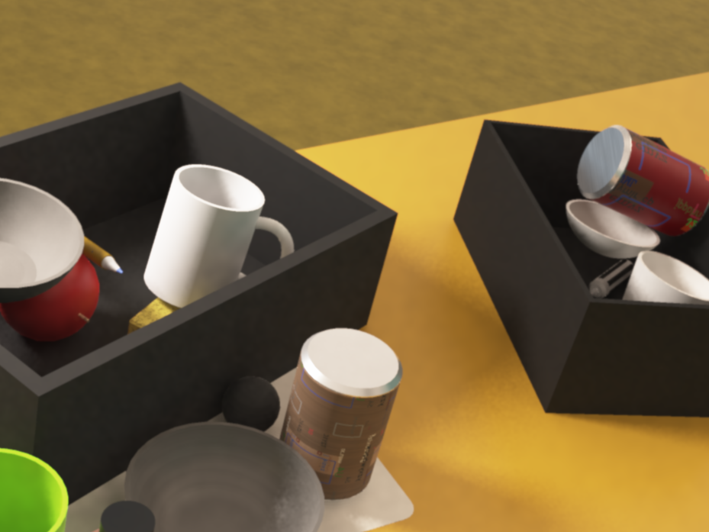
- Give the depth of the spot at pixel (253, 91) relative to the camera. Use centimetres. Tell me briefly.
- Roughly 286.1 cm.
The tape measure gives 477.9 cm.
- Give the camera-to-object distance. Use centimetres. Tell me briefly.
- According to the information above, 477.9 cm.
